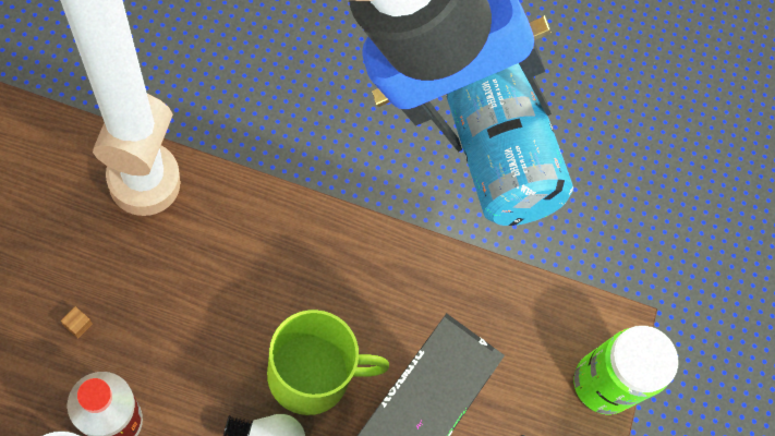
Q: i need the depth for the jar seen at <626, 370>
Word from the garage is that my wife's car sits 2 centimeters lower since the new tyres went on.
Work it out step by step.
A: Physical size ~ 6.8 cm
Endpoints: (609, 339), (640, 400)
Size in the image = sqrt((640 - 609)**2 + (400 - 339)**2) = 68 px
Focal length ~ 980 px
Distance from the camera = focal length * physical size / size in the image = 980 * 6.8 / 68 = 98.0 cm
